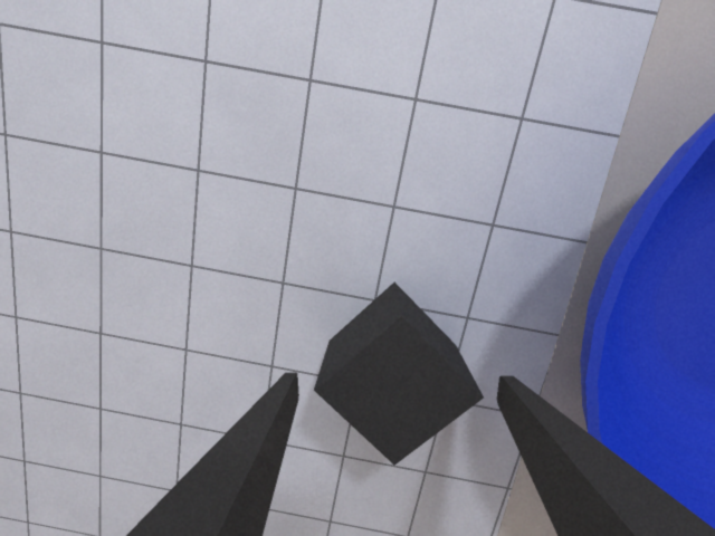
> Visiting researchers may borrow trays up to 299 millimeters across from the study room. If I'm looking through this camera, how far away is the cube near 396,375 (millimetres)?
roughly 102 millimeters
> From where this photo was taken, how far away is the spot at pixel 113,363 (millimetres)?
roughly 150 millimeters
